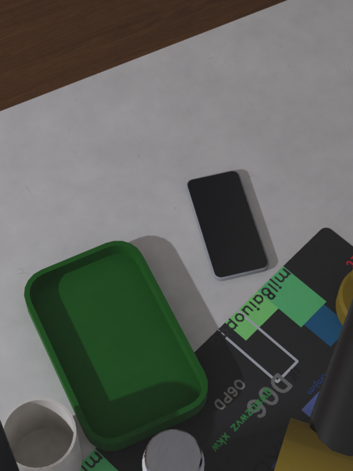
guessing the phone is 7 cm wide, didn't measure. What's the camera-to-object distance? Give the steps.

True size ≈ 7.2 cm
Endpoints: (200, 233), (253, 217)
Apparent size = √((253 - 200)² + (233 - 217)²) = 55 px
Focal length ≈ 1120 px
Depth = focal length × true size / apparent size = 1120 × 7.2 / 55 = 146.6 cm
